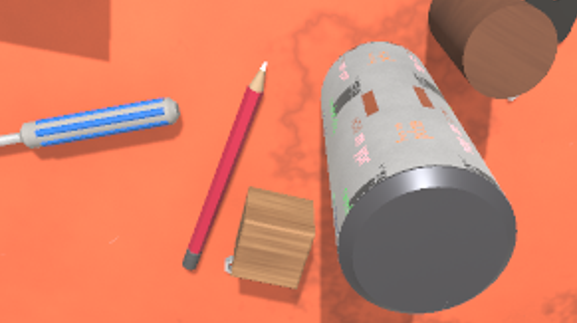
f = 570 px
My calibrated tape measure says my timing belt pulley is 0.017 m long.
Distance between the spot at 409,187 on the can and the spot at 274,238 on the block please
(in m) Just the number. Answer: 0.13
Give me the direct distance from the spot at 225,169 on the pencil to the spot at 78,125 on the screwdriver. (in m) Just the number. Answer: 0.07
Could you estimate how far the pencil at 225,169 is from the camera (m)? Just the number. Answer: 0.29
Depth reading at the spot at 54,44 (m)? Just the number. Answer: 0.27
